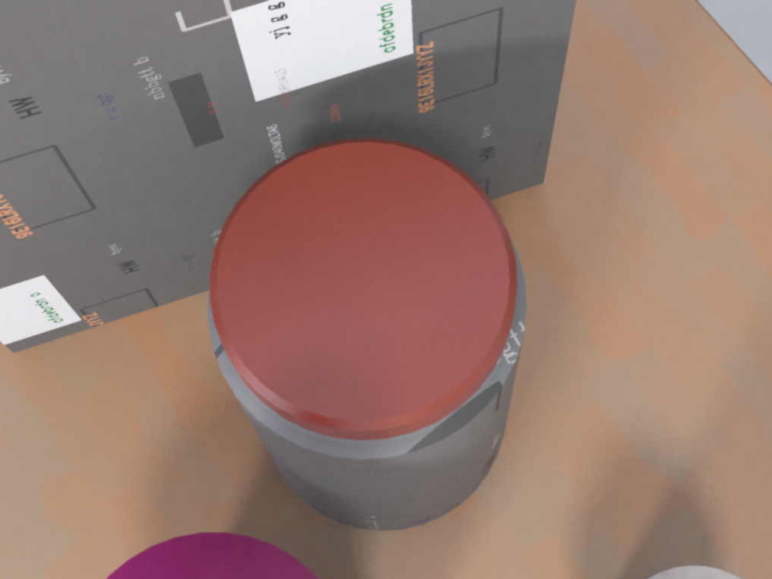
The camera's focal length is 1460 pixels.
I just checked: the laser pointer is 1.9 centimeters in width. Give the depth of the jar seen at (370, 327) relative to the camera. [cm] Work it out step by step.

True size ≈ 7.8 cm
Endpoints: (242, 408), (515, 249)
Apparent size = √((515 - 242)² + (408 - 249)²) = 316 px
Distance from the camera = focal length · true size / apparent size = 1460 · 7.8 / 316 = 36.0 cm
